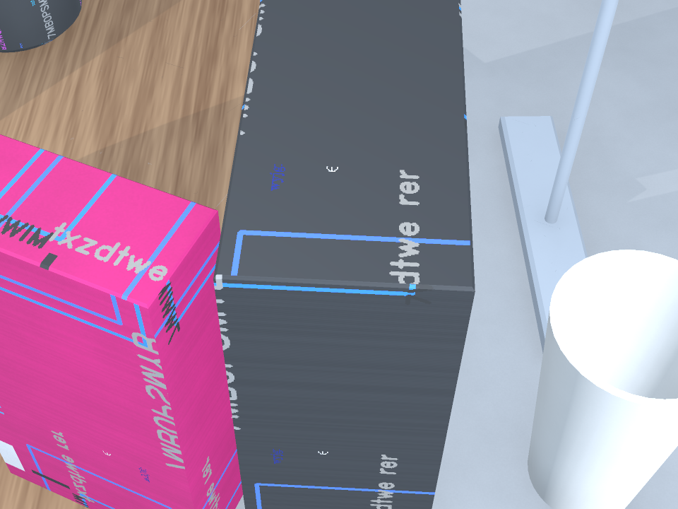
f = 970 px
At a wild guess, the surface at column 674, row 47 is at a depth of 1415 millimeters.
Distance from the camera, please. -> About 612 millimeters
